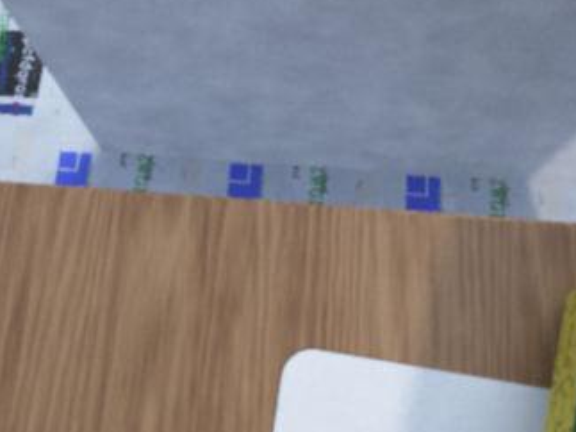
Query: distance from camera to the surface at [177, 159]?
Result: 110.2 centimetres
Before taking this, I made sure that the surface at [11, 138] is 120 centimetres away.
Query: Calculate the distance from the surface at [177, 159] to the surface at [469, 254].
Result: 95.5 centimetres
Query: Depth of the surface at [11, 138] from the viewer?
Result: 120 centimetres
